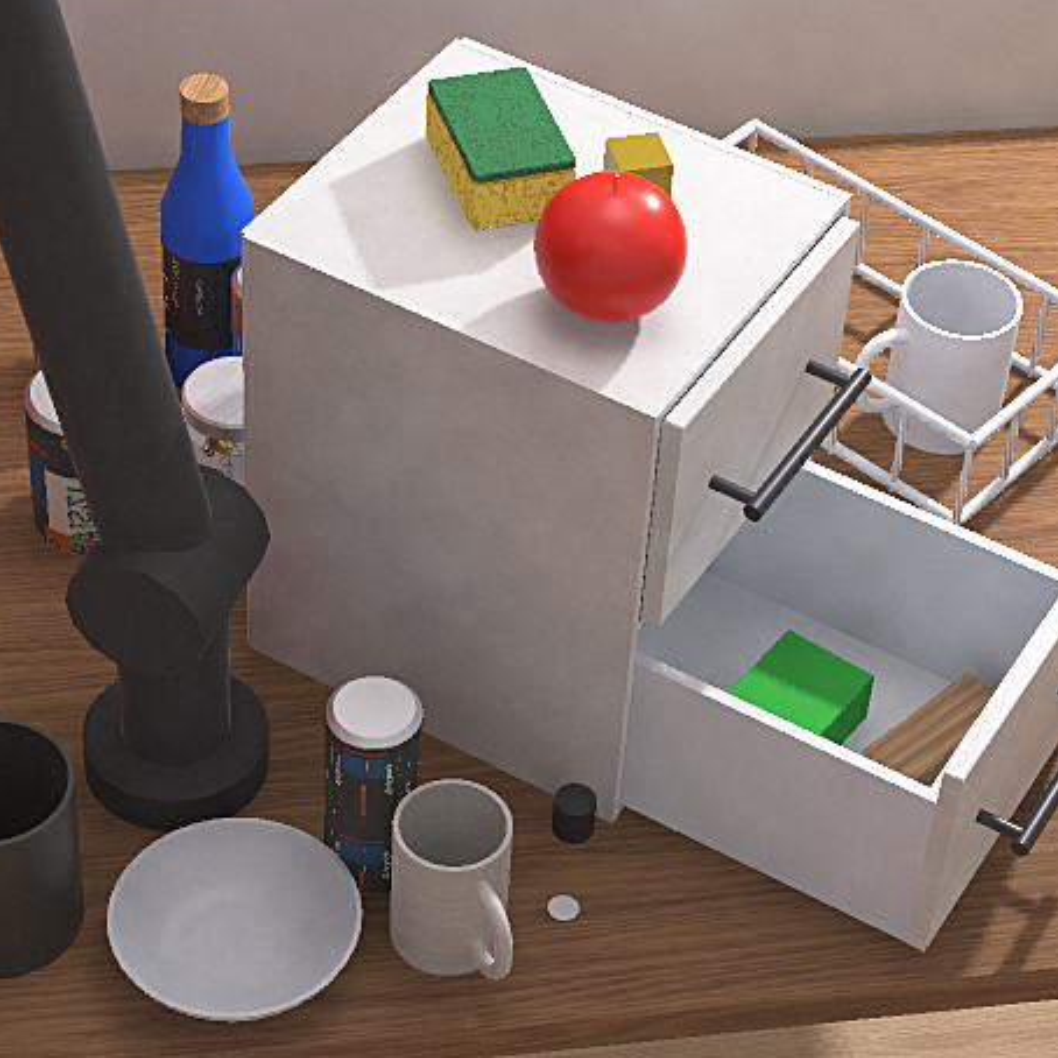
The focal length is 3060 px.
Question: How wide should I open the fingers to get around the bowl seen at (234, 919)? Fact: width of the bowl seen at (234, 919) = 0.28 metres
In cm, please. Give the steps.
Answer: Physical size = 28.0 cm, as given
Answer: 28.0 cm
